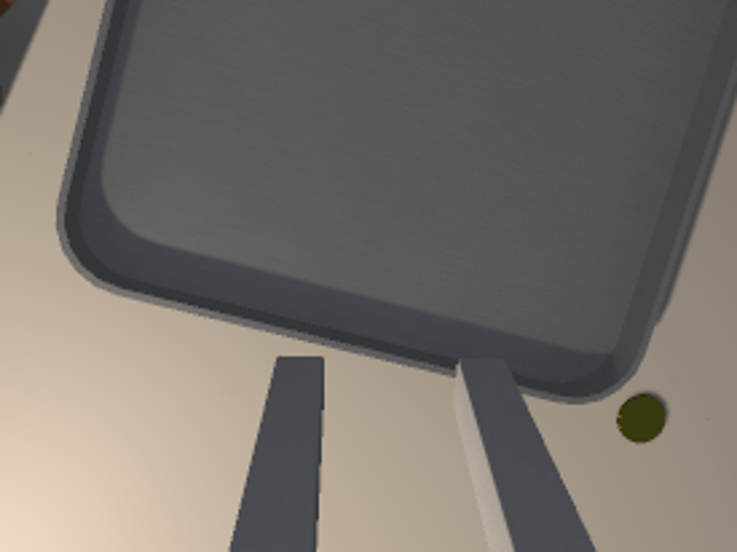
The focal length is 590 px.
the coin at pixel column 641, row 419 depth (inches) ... 12
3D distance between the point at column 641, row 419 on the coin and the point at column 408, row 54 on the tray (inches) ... 8
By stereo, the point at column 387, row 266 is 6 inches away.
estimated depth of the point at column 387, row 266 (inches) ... 6
